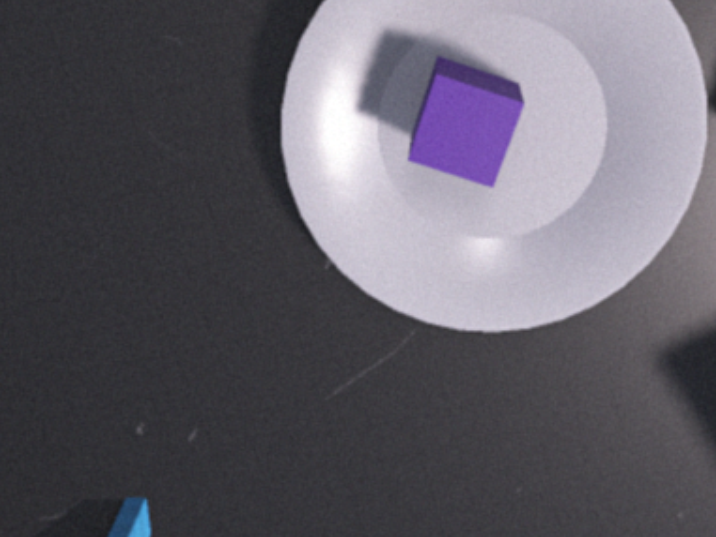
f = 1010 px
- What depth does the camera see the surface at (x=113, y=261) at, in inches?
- The camera is 15.5 inches from the surface at (x=113, y=261).
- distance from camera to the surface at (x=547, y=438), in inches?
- I'd say 16.1 inches.
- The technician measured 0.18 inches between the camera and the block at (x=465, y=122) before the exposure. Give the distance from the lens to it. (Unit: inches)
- It looks closer to 12.9 inches, so I'd double-check that 0.18 inches.
